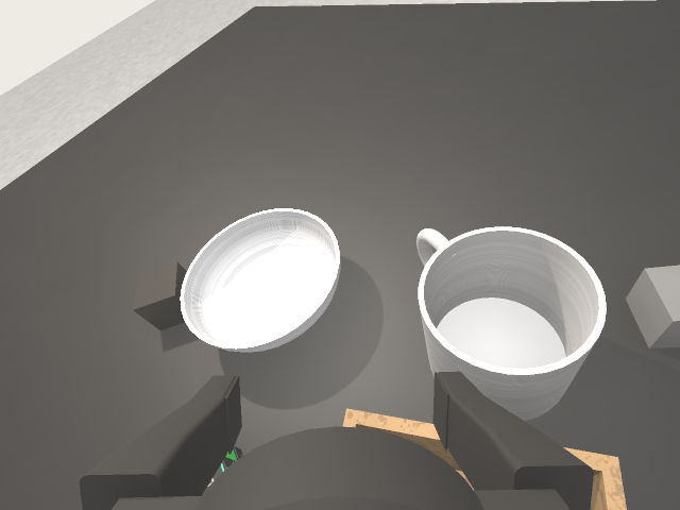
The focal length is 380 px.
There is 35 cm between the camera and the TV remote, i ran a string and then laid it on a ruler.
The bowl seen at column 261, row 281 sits 35 cm from the camera.
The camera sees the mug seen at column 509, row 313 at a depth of 27 cm.
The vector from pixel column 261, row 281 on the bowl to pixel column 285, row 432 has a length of 13 cm.
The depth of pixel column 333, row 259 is 31 cm.
